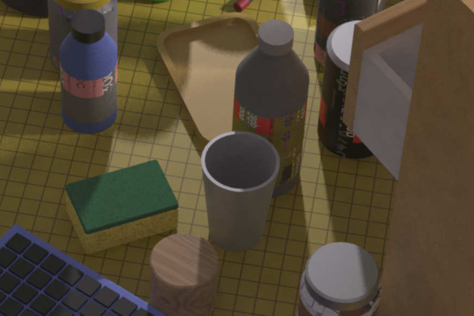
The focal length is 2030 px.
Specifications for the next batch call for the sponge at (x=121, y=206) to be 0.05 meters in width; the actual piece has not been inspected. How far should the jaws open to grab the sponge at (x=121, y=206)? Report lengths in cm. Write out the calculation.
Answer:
Distance ≈ 177.0 cm
Endpoints: (112, 171), (132, 240)
Span in the image = √((132 − 112)² + (240 − 171)²) = 72 px
Actual span = distance × span in the image ÷ focal length = 177.0 × 72 ÷ 2030 = 6.3 cm
